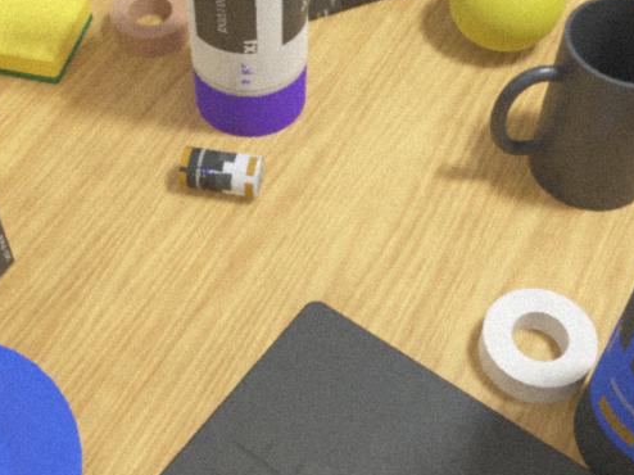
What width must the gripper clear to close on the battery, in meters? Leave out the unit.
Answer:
0.024
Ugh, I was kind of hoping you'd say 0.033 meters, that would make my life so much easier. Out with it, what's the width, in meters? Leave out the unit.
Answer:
0.024
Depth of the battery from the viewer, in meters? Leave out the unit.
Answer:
0.635
